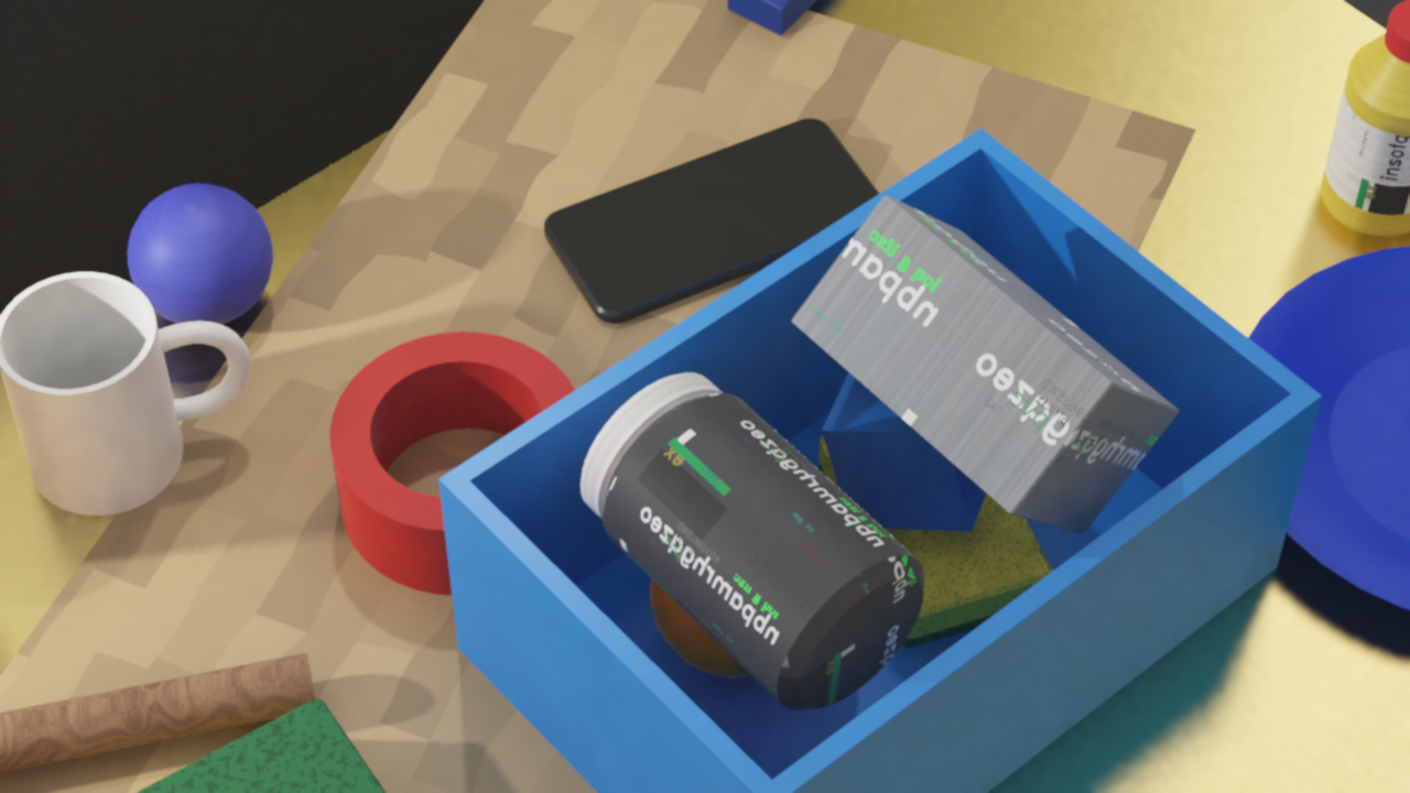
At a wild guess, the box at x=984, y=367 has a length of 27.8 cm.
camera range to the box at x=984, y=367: 114.9 cm.
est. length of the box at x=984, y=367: 14.8 cm.
